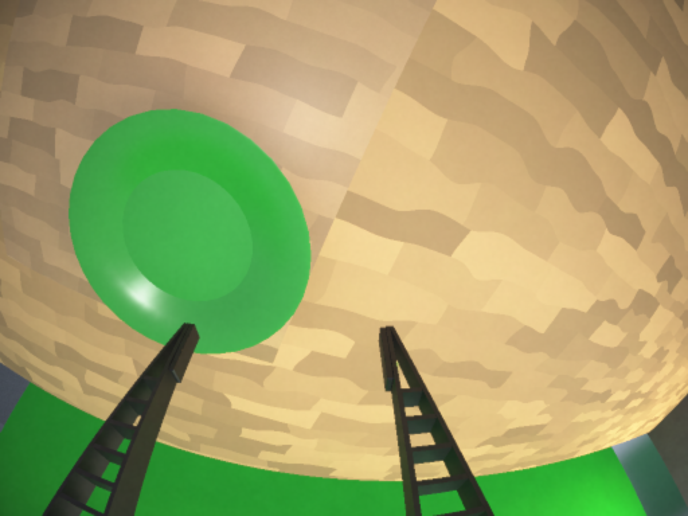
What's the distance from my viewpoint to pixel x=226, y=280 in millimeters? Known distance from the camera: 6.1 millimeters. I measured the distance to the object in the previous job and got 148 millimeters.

I think there's been a mix-up: it looks like 189 millimeters, not 6.1 millimeters.

